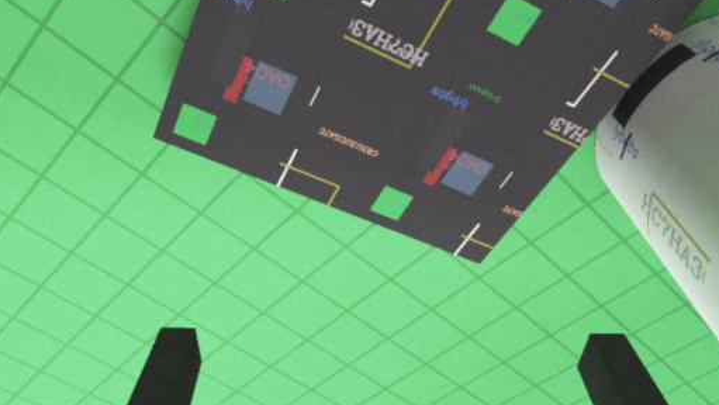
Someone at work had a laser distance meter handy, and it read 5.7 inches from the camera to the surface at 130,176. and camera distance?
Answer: 5.7 inches.
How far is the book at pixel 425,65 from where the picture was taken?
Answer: Around 4.7 inches.
